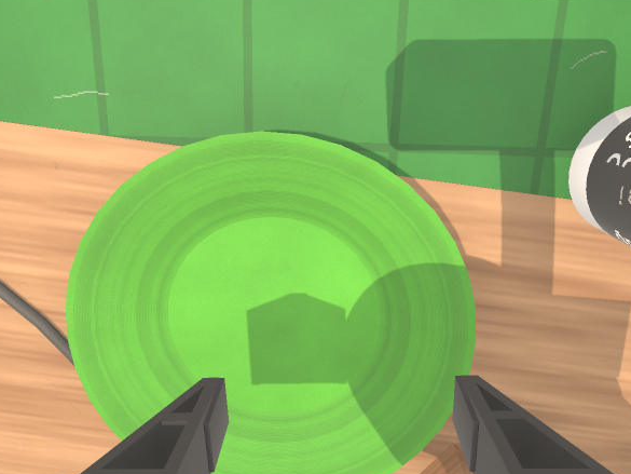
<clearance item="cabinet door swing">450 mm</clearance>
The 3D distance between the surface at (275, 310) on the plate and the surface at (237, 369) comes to 34 mm.
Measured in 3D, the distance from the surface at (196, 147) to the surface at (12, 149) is 84 mm.
